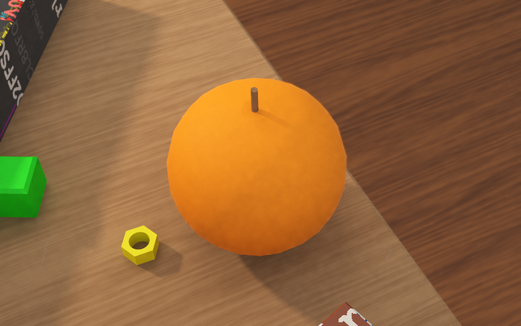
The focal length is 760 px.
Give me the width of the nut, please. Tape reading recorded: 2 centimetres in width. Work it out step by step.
True size ≈ 2.0 cm (given)
There's nothing to calculate: the width is 2.0 cm.
